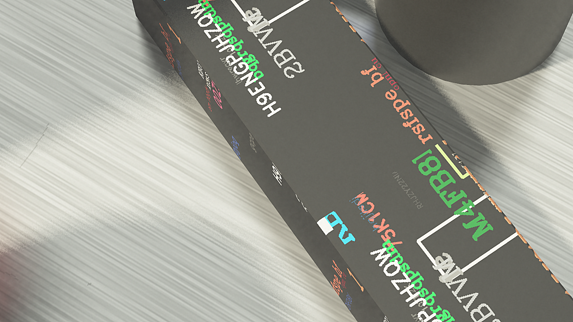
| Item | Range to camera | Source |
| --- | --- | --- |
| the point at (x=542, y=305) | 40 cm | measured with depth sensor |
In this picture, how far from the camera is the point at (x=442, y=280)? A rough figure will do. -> 40 cm
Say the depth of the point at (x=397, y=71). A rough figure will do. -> 49 cm
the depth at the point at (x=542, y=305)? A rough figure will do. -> 40 cm
